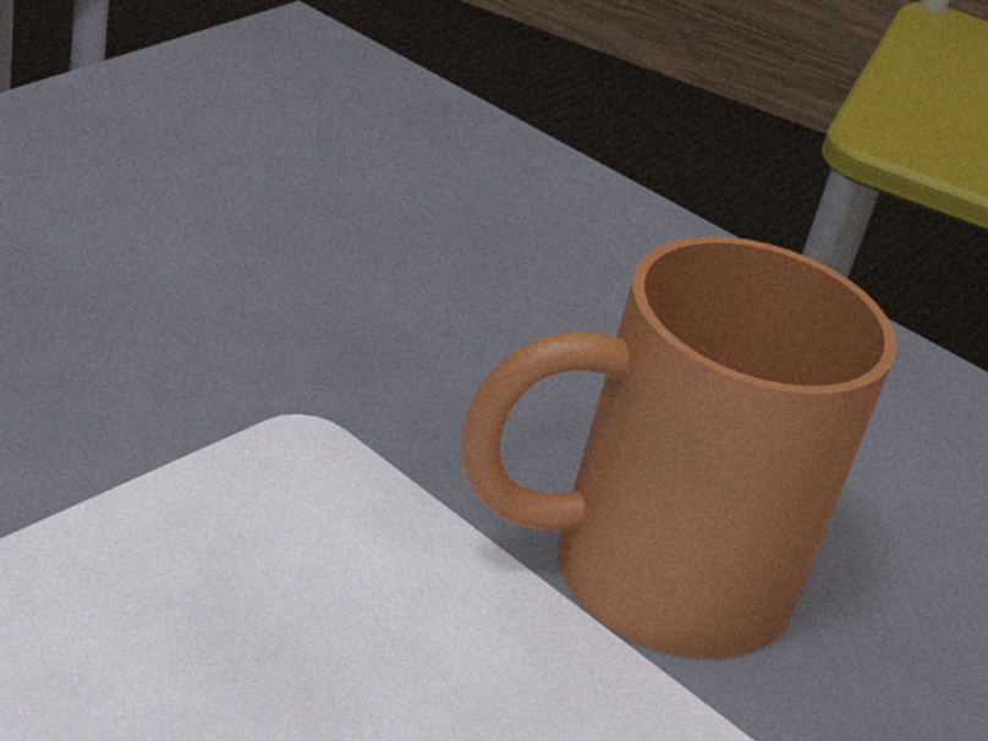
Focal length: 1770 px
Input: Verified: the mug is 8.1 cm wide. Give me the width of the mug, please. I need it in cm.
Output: 8.1 cm
